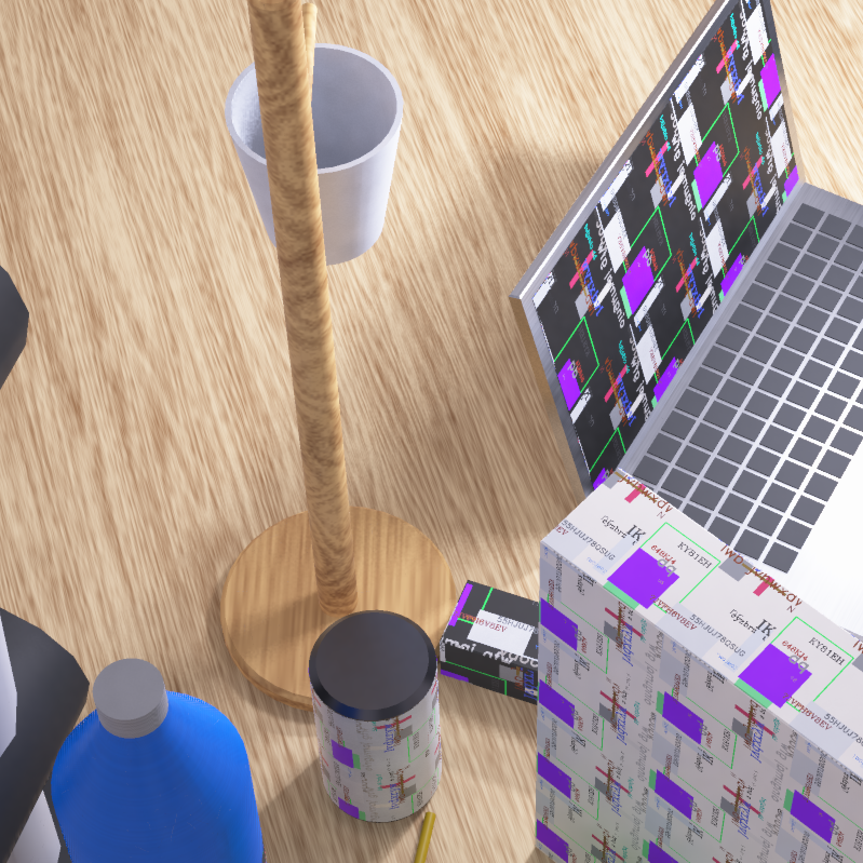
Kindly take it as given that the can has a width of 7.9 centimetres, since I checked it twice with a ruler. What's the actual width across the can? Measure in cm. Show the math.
Actual size ≈ 7.9 cm (given)
So the width is 7.9 cm.
